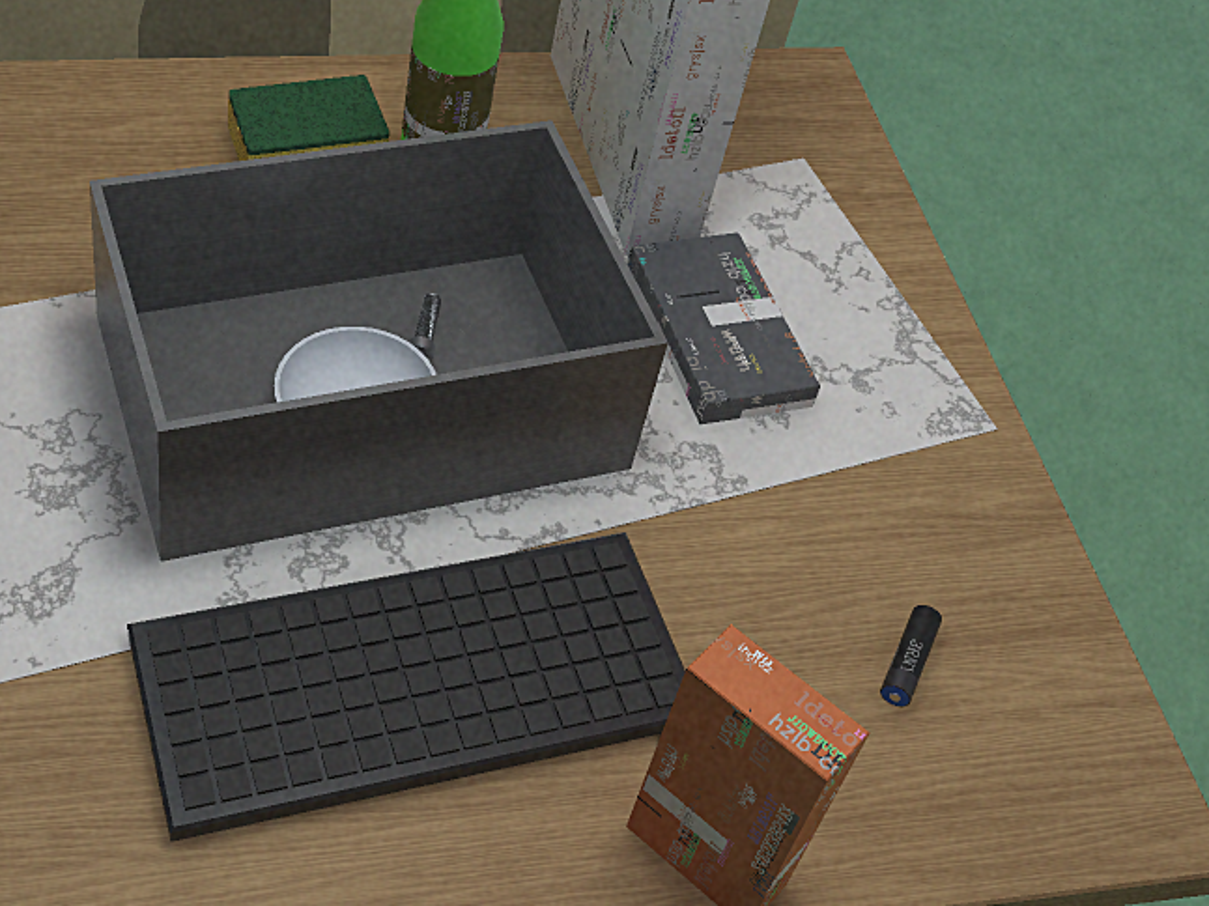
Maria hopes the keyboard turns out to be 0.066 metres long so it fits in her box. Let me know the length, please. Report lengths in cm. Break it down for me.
Distance from the camera ~ 99.8 cm
Endpoints: (148, 733), (666, 626)
Span in the image = sqrt((666 - 148)**2 + (733 - 626)**2) = 529 px
Focal length ~ 1790 px
Actual span = distance from the camera * span in the image / focal length = 99.8 * 529 / 1790 = 29.5 cm
